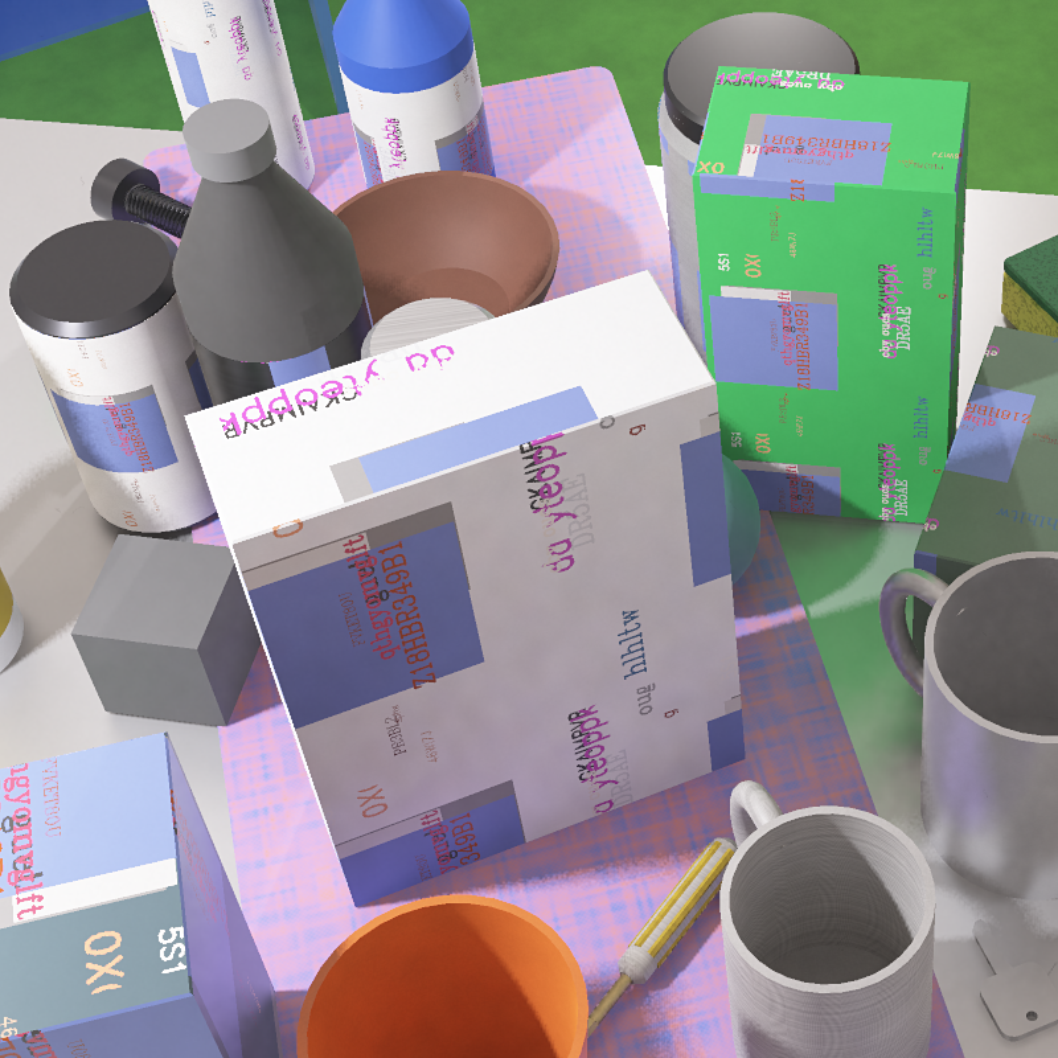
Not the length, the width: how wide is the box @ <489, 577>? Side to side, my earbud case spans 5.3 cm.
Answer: ~15.5 cm
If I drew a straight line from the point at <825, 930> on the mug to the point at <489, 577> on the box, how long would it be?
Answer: ~18.1 cm
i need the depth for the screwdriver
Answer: ~79.2 cm
